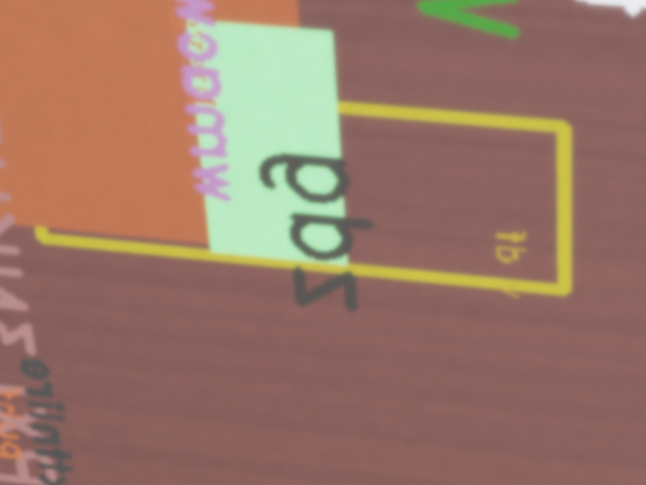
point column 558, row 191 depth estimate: 220 mm.
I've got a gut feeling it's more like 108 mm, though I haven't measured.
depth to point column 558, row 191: 220 mm.
